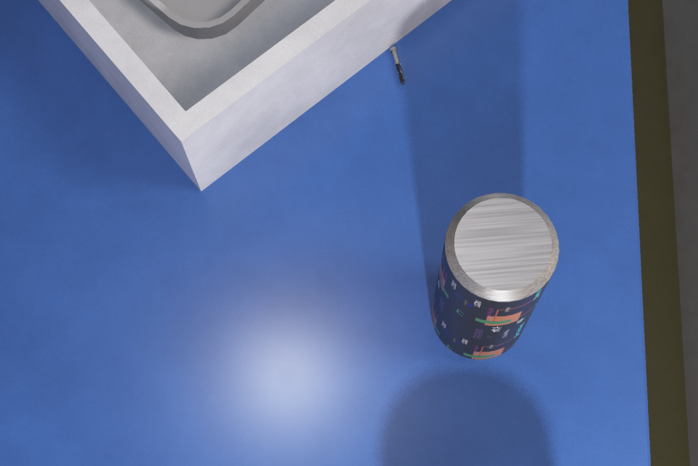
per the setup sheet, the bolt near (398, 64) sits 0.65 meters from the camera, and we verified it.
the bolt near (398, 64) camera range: 0.65 meters
